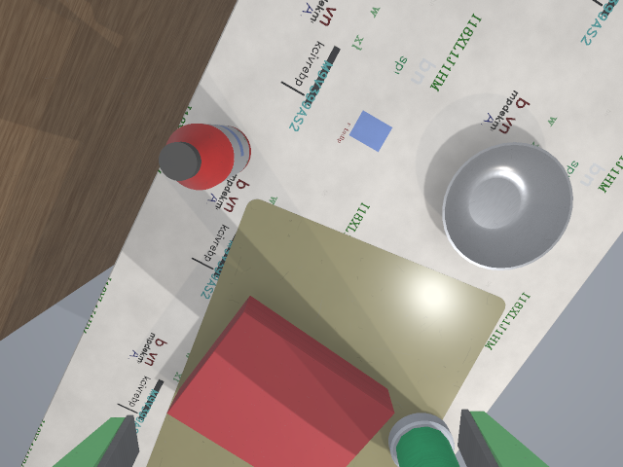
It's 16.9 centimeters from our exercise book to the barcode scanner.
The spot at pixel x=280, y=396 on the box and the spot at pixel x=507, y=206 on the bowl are 37 centimeters apart.
